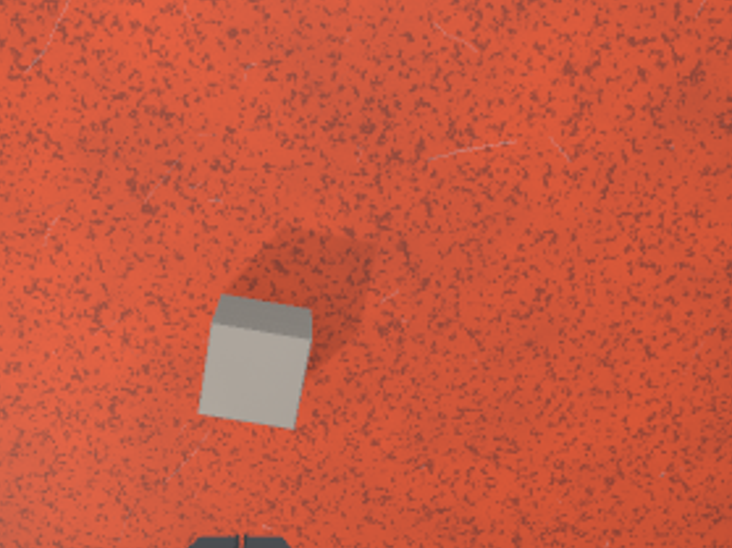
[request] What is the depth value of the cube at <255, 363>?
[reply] Roughly 22.8 cm.
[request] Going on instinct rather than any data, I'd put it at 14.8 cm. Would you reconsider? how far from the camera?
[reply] Roughly 22.8 cm.
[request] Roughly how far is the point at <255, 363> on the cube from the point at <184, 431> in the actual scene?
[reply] Roughly 5.7 cm.
